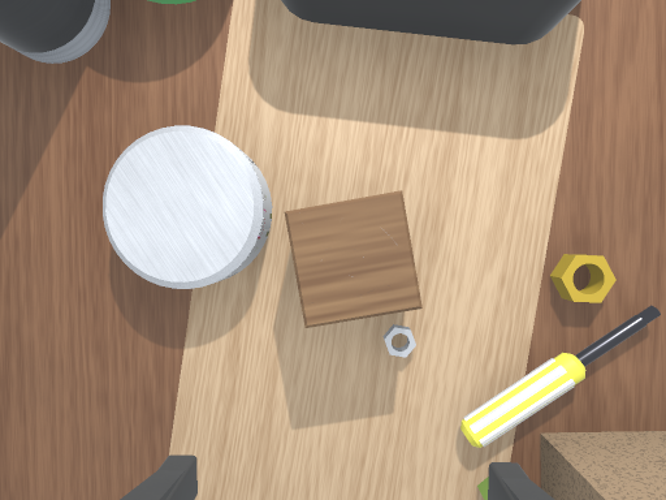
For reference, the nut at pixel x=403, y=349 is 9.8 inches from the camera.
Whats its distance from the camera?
9.8 inches
